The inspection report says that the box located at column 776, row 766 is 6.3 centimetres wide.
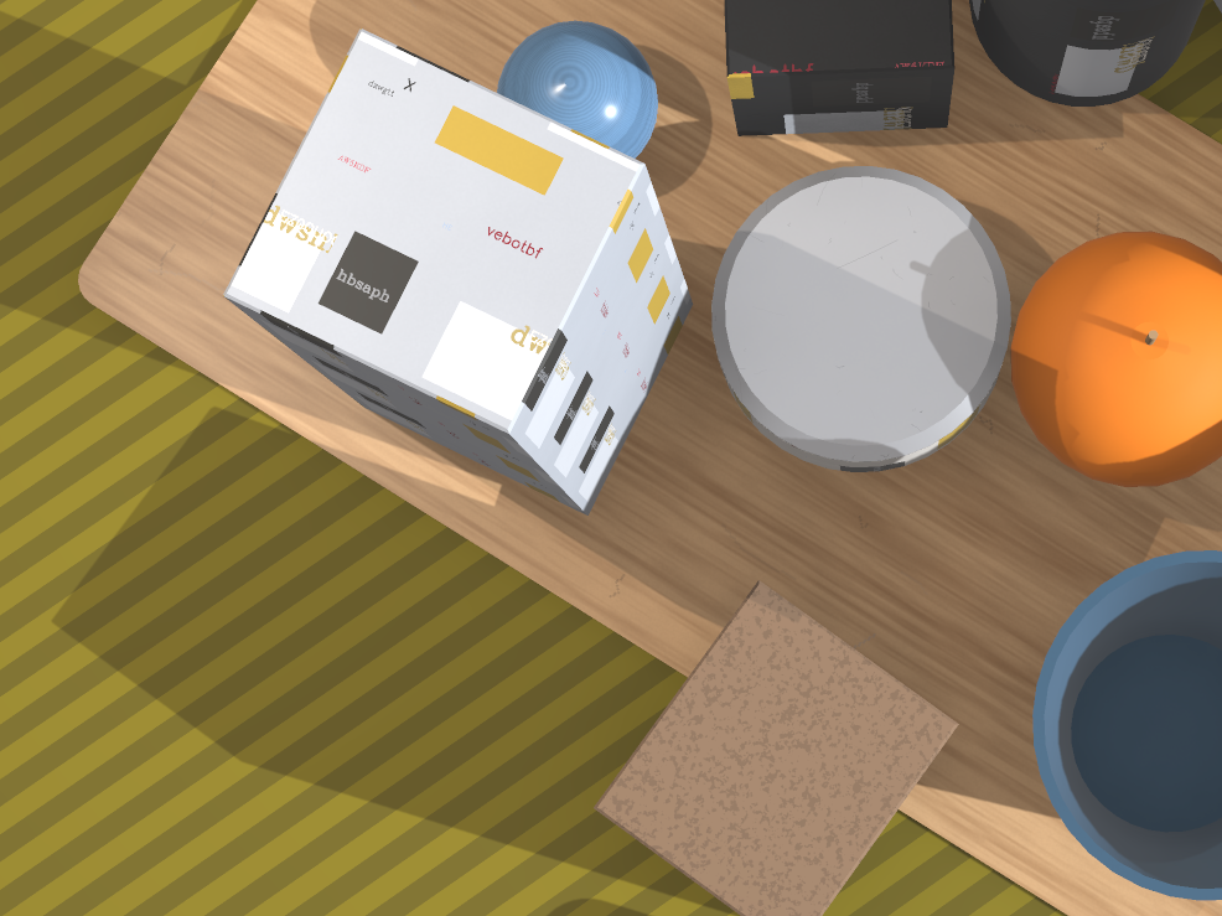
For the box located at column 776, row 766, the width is 6.3 centimetres.
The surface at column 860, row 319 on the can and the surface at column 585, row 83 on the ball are 10.1 centimetres apart.
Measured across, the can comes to 8.4 centimetres.
